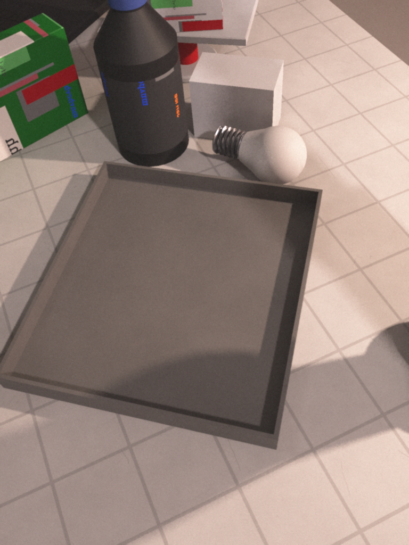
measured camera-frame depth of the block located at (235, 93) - 18.7in.
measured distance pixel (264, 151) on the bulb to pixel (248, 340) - 6.3in.
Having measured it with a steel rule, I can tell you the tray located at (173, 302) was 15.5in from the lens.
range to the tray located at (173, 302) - 15.5in.
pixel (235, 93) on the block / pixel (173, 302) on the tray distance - 7.3in.
